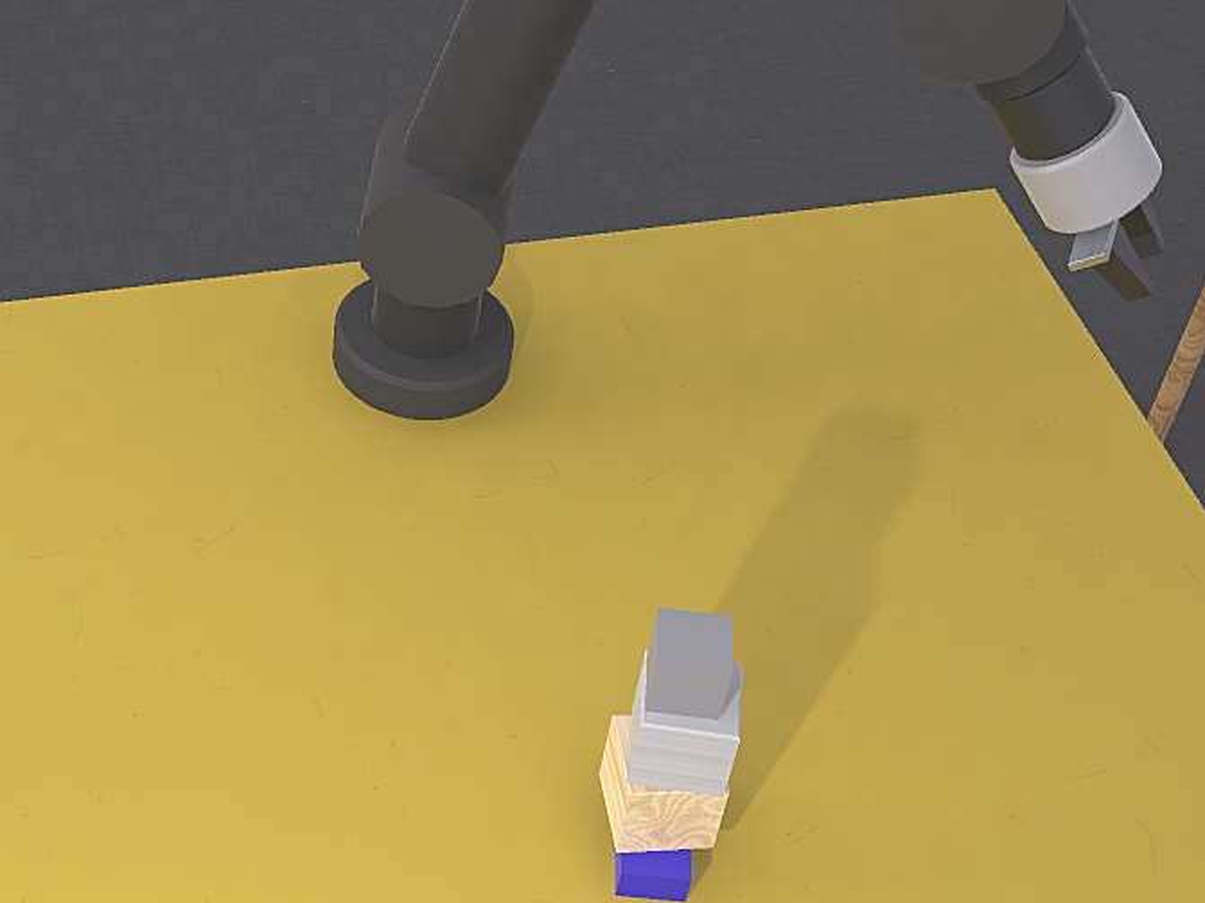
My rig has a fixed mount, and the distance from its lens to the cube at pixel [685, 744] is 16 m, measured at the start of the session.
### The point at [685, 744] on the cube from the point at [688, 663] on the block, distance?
0.05 m.

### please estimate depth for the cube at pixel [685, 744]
16 m can't be right. It looks like about 1.25 m.

